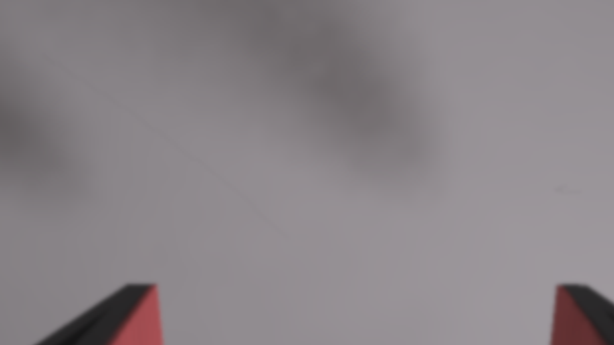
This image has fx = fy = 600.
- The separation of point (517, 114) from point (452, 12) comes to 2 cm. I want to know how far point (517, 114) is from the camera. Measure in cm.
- 9.7 cm
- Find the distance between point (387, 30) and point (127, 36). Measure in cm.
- 4.1 cm
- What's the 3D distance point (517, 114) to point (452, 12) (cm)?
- 2 cm
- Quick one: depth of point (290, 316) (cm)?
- 10.9 cm
